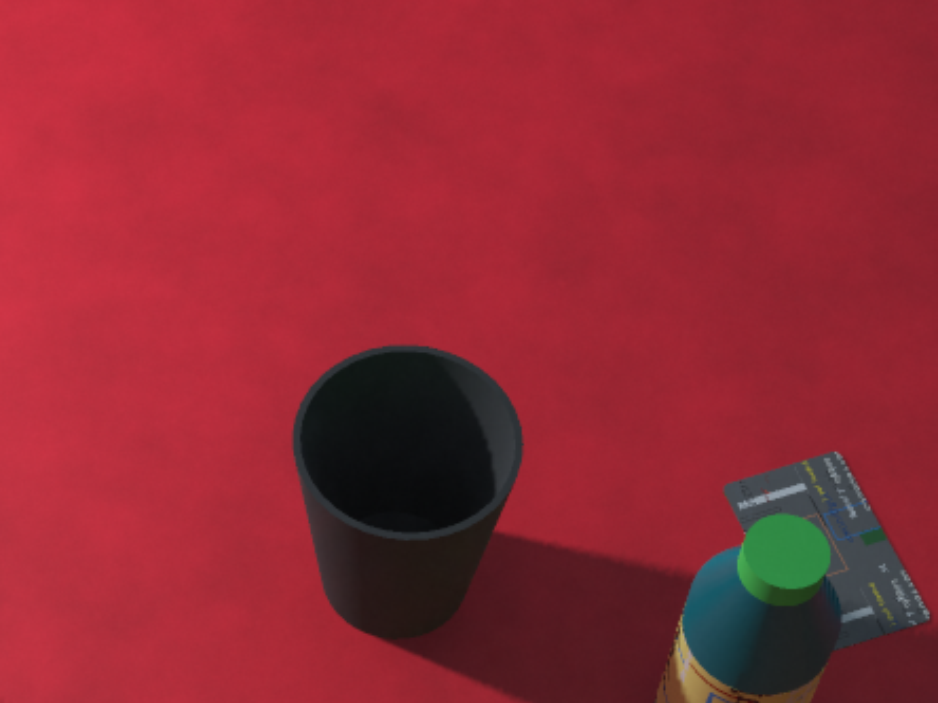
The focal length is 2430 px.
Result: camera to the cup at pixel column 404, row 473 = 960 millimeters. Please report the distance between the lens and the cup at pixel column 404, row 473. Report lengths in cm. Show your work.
Distance: about 96.0 cm (your figure)
No estimate is needed, so the answer is 96.0 cm.
